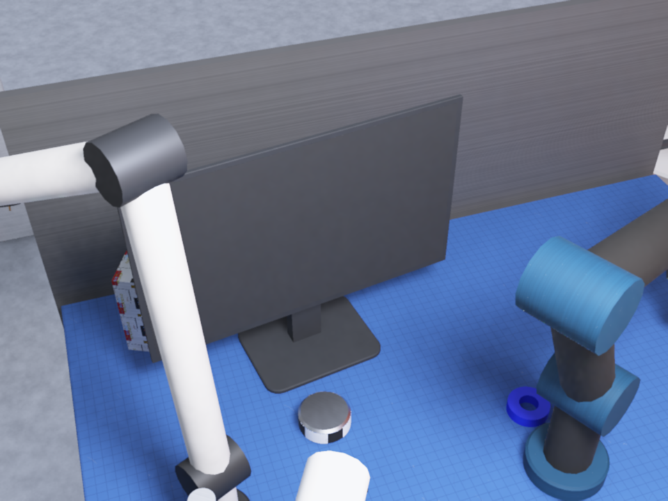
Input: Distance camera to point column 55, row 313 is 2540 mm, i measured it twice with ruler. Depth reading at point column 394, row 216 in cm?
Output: 123cm.
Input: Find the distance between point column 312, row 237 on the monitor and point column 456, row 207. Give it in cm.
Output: It comes to 47cm.
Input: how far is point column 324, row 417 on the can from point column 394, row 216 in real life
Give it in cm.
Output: It comes to 31cm.
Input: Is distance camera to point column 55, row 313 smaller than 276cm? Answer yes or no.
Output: Yes
